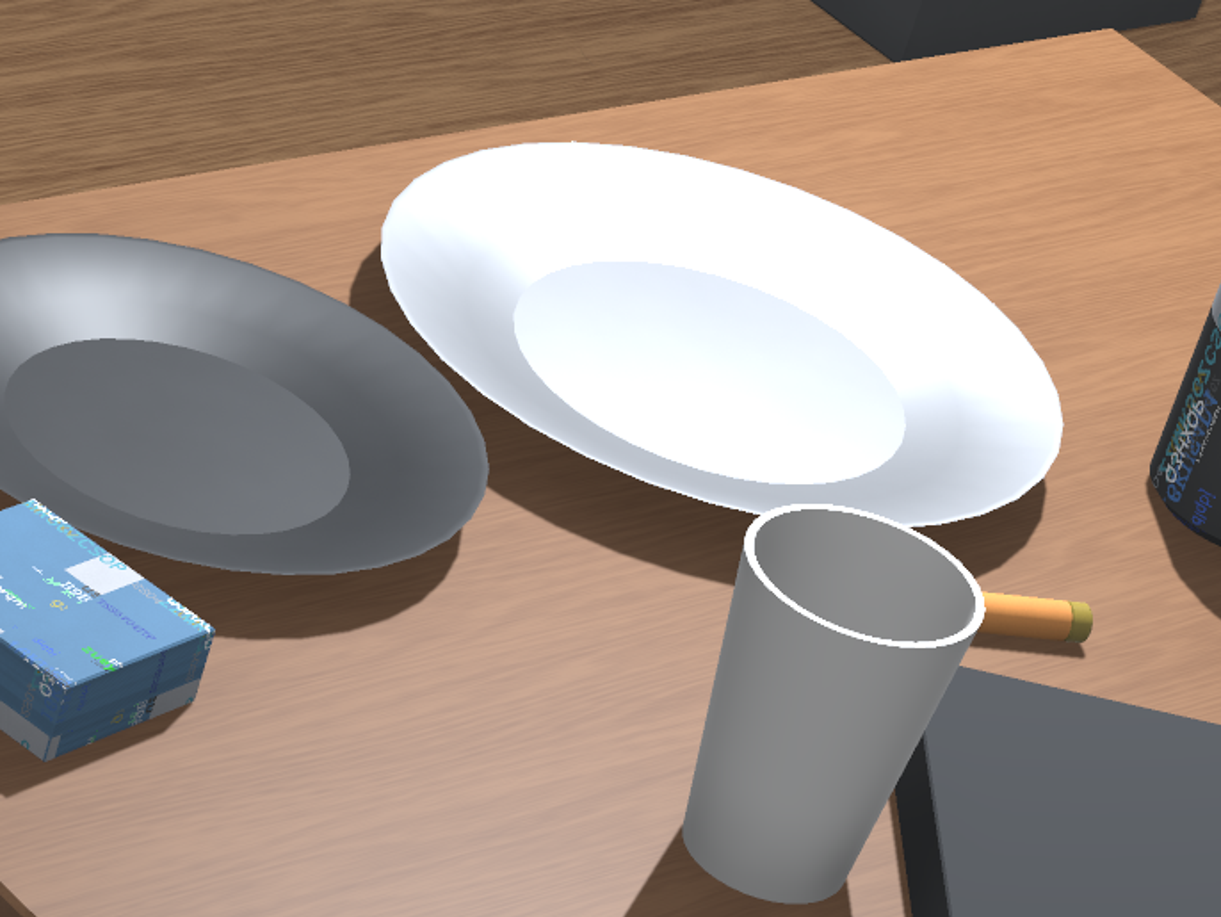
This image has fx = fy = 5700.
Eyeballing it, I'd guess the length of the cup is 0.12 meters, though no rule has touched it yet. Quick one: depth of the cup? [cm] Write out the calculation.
True size ≈ 12.9 cm
Edges: (709, 871), (893, 521)
Size in pixels = √((893 − 709)² + (871 − 521)²) = 395 px
Depth = focal length × true size / size in pixels = 5700 × 12.9 / 395 = 186.2 cm
